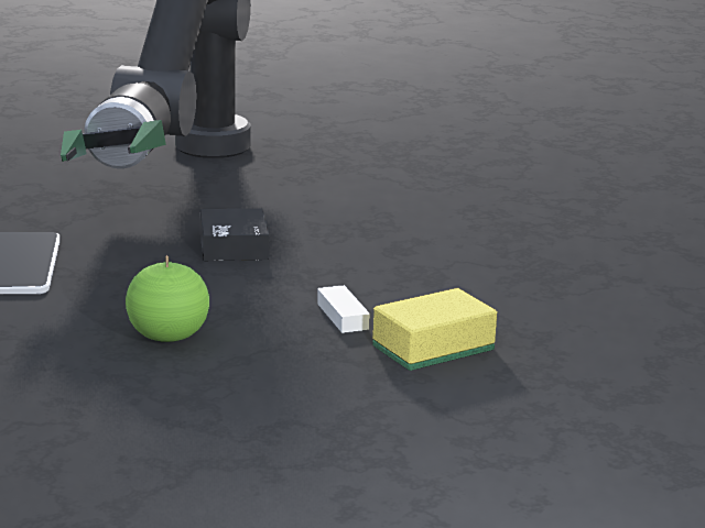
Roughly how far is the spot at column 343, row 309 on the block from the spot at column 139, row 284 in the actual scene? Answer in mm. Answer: roughly 200 mm
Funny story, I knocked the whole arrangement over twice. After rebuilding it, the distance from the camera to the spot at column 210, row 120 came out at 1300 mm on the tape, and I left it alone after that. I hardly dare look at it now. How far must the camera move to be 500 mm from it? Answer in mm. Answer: 800 mm
